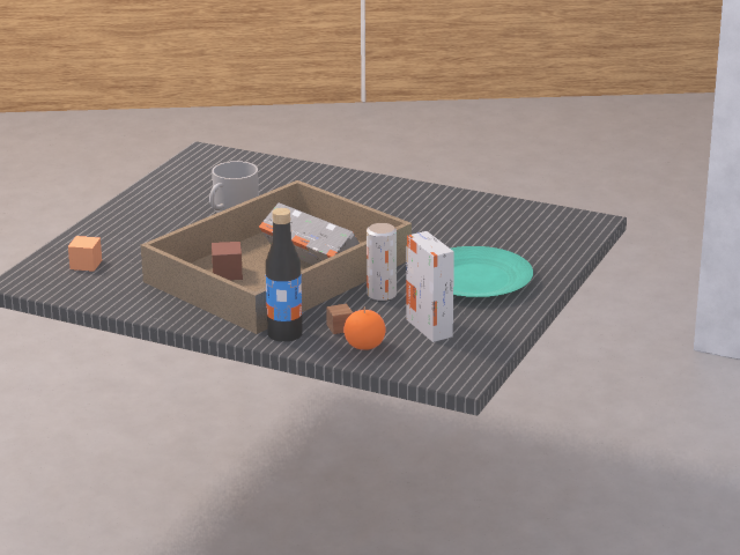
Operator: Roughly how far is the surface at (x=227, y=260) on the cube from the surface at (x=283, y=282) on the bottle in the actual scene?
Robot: Approximately 0.27 m.
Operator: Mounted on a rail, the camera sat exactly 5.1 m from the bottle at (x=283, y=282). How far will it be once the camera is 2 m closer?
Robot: 3.1 m.
